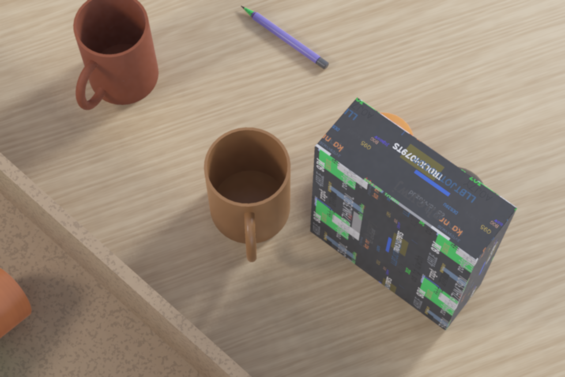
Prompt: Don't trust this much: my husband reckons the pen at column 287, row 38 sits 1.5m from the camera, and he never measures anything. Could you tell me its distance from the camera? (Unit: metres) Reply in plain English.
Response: Depth: 1.311m.

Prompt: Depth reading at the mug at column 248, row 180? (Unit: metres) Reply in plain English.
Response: About 1.25m from the camera.

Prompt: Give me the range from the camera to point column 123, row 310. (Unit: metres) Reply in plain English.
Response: Its depth is about 1.196m.

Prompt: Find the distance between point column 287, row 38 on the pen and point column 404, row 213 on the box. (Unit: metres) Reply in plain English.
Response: ~0.358m

